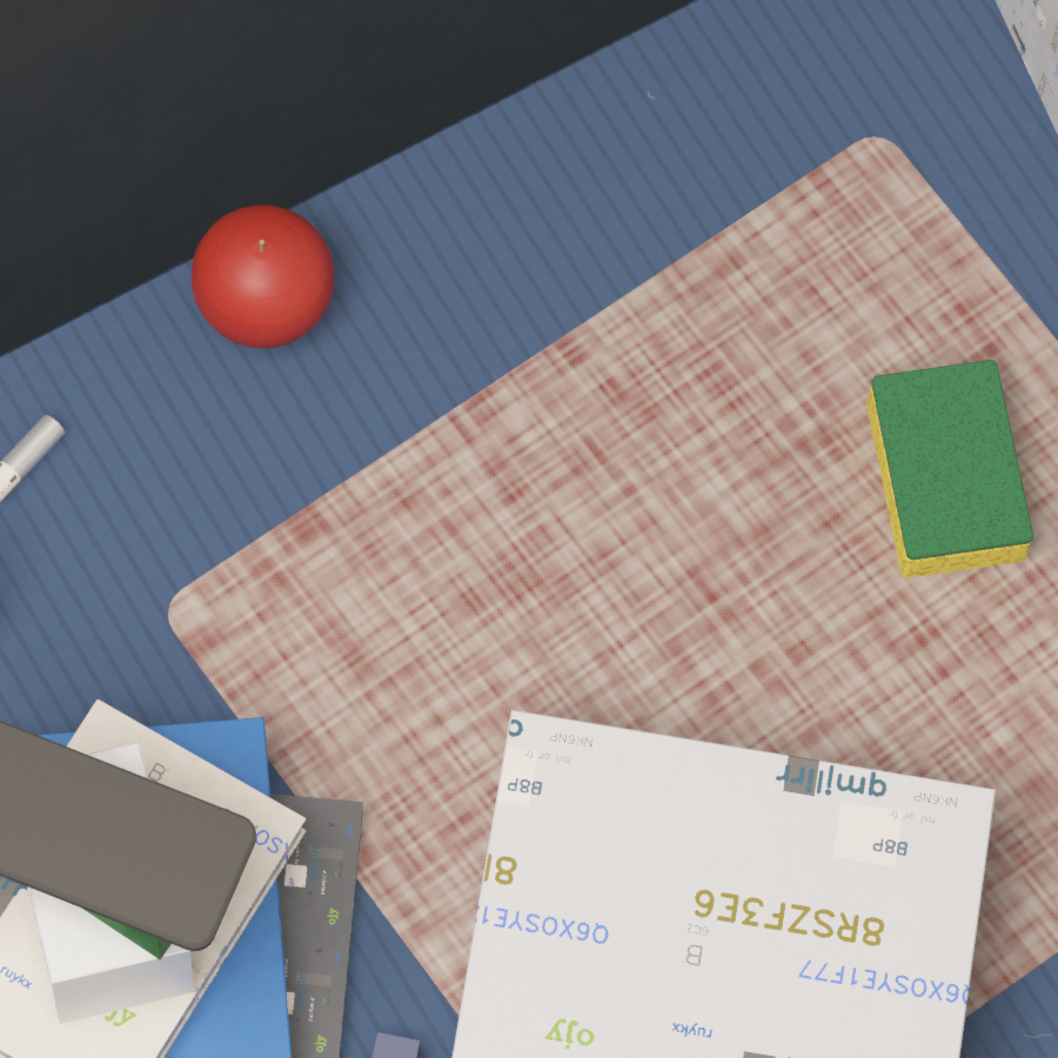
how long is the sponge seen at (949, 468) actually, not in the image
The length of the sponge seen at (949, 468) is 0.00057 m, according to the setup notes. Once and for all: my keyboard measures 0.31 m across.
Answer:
0.00057 m can't be right. It looks like about 0.11 m.
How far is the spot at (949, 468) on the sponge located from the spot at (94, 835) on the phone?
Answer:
0.51 m
